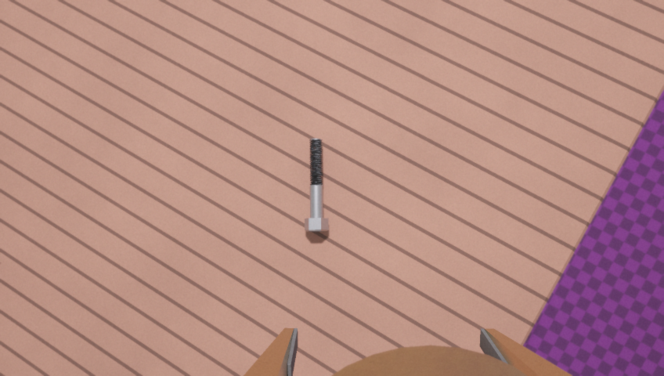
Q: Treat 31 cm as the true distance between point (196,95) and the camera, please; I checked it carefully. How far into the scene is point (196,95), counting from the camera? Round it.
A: 31 cm
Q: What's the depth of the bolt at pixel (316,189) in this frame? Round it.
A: 28 cm
